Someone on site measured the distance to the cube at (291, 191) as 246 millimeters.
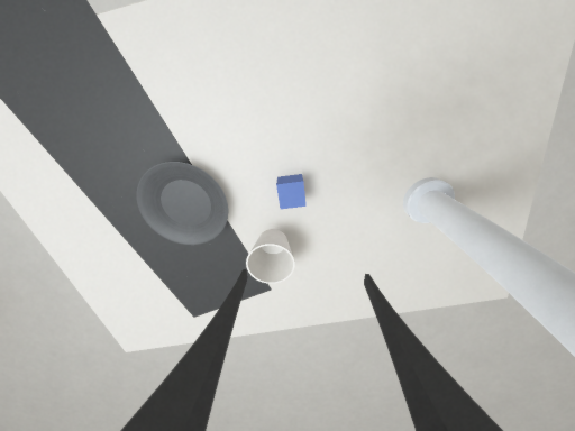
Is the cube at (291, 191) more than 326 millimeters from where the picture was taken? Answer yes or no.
No.
